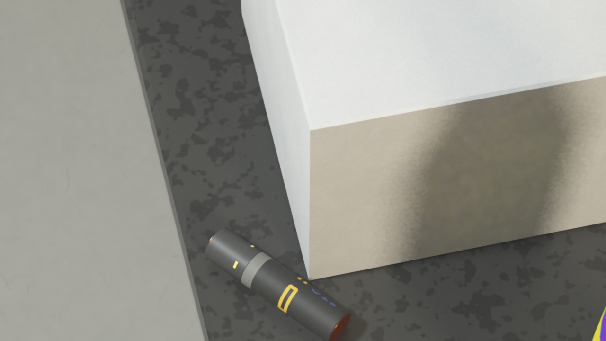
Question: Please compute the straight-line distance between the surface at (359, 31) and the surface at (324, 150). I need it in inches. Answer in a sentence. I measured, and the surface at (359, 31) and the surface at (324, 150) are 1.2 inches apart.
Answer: The surface at (359, 31) and the surface at (324, 150) are 1.2 inches apart.

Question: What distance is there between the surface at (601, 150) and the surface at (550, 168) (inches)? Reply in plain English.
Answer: Straight-line distance, the surface at (601, 150) to the surface at (550, 168): 0.5 inches.

